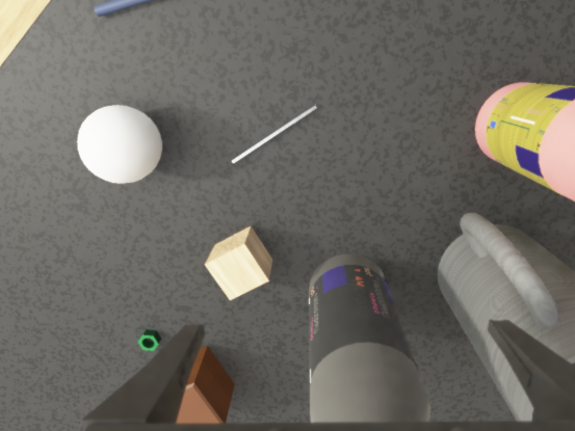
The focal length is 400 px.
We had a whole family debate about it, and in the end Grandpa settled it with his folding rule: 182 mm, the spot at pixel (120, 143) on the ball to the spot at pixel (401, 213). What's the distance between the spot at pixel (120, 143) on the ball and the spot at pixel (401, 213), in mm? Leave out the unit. 182
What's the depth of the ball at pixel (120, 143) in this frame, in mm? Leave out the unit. 222
